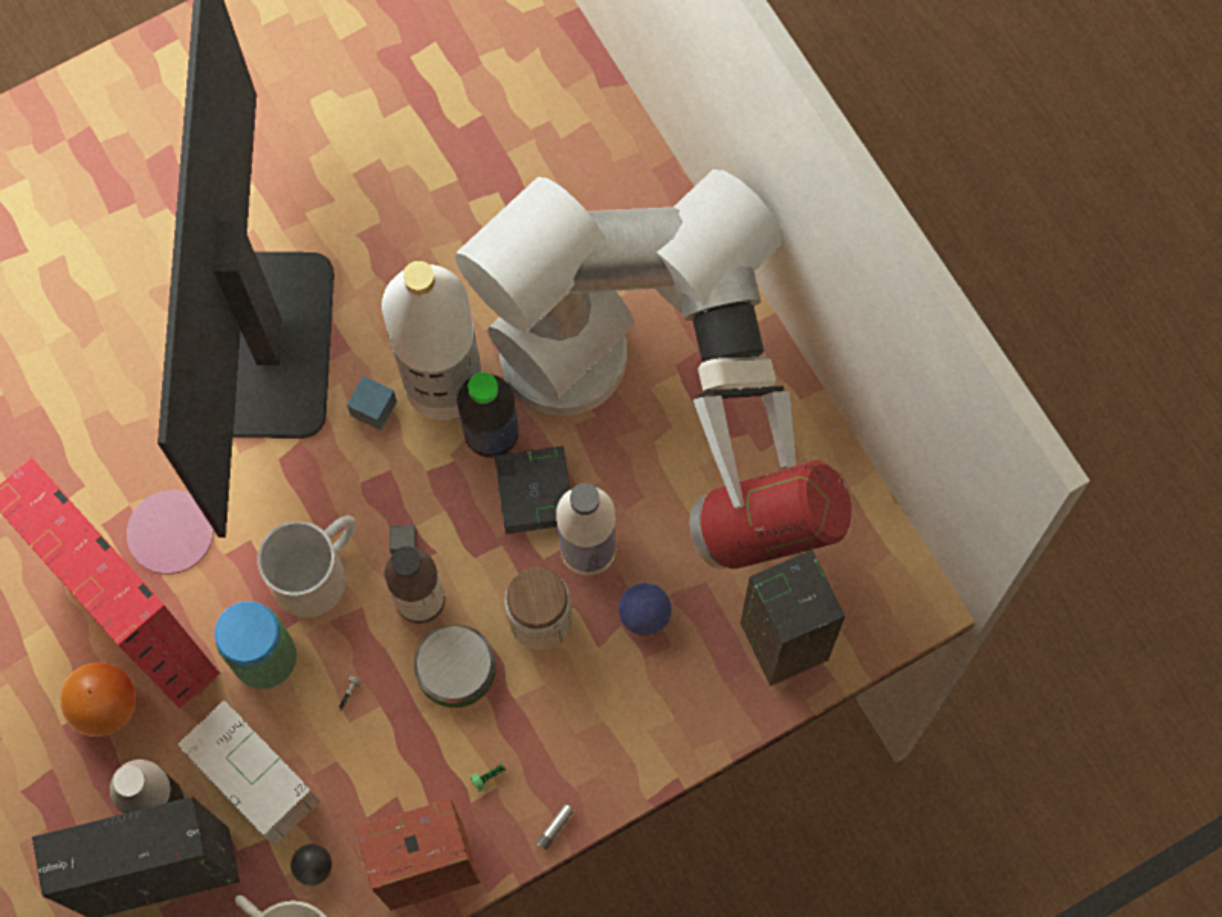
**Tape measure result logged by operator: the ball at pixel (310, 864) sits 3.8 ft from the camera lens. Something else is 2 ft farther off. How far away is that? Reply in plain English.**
It works out to 5.8 ft.

